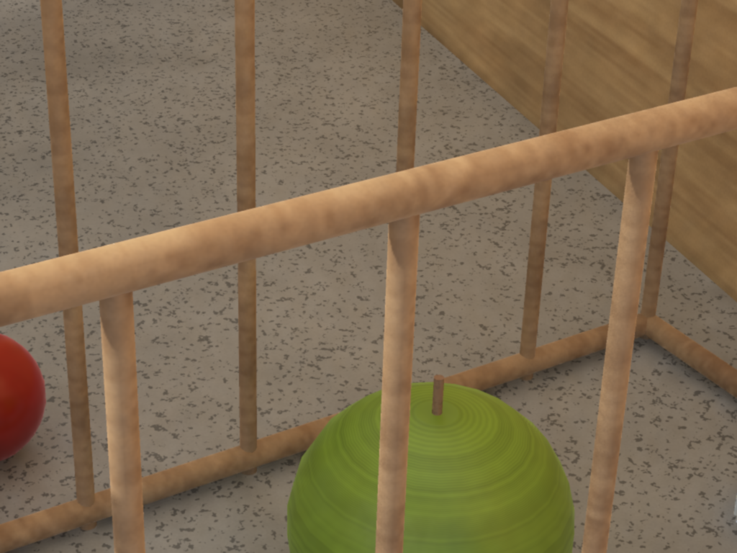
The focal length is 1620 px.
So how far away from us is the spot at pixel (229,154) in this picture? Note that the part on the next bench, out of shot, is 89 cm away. 67.3 cm
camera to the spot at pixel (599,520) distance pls 32.9 cm
